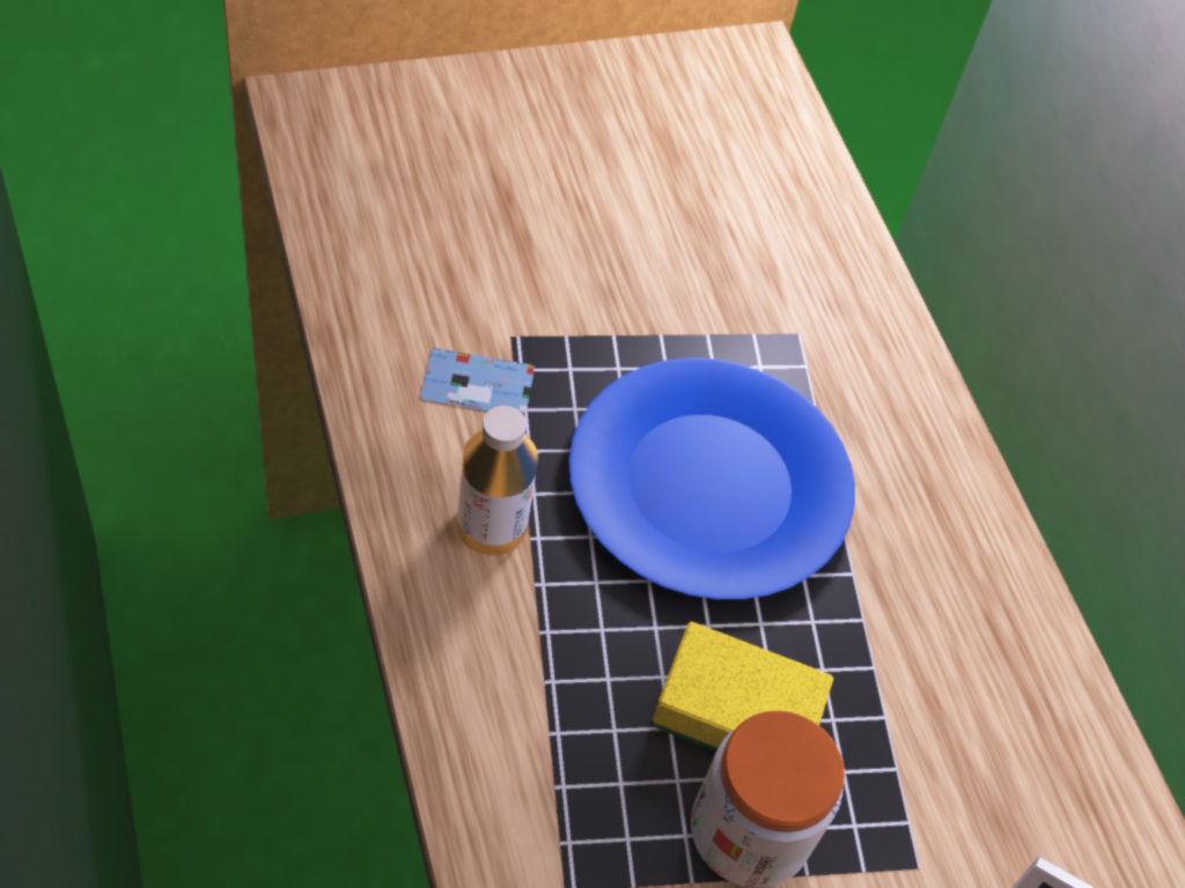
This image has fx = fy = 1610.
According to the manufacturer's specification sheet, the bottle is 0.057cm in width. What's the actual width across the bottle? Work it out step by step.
0.057cm can't be right, so I'll go by the picture.
Depth ~ 116.2 cm
Endpoints: (460, 476), (533, 484)
Span in pixels = sqrt((533 - 460)**2 + (484 - 476)**2) = 73 px
Actual span = depth * span in pixels / focal length = 116.2 * 73 / 1610 = 5.3 cm
